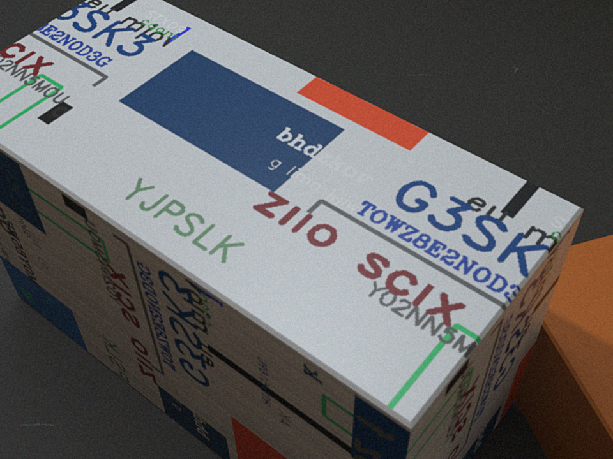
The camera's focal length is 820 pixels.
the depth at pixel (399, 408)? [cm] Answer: 15cm.
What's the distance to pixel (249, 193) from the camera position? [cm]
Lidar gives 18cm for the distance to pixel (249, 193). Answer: 18cm.
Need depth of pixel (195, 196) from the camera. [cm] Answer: 18cm.
